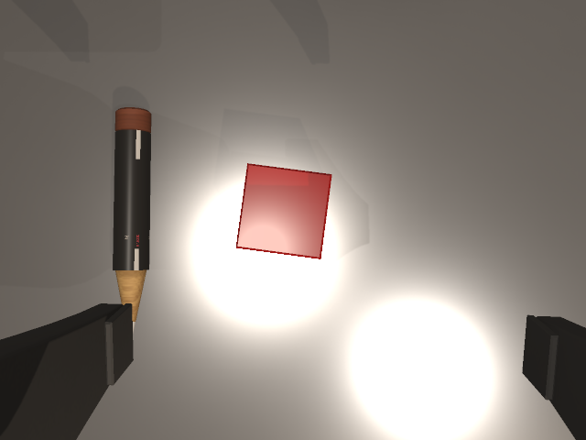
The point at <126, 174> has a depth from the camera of 25.6cm.
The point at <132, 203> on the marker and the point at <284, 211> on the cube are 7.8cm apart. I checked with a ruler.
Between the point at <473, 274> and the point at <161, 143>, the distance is 17.4cm.
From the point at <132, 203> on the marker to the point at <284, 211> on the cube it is 7.8cm.
